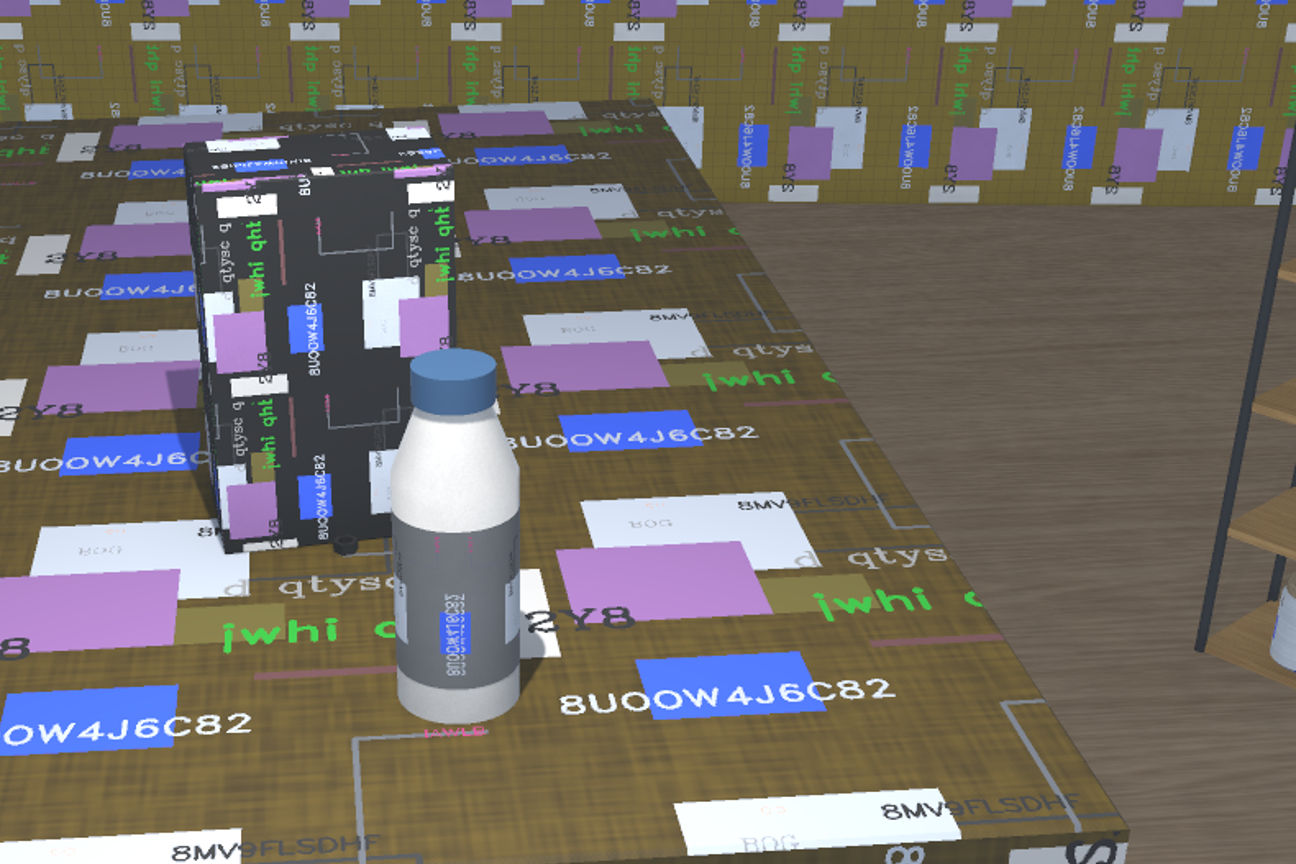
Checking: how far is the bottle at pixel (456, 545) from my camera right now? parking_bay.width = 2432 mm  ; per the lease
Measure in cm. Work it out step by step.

Physical size ≈ 13.8 cm
Edges: (455, 350), (455, 723)
Size in pixels = 723 - 350 = 373 px
Focal length ≈ 1960 px
Distance from the camera = focal length × physical size / size in pixels = 1960 × 13.8 / 373 = 72.5 cm
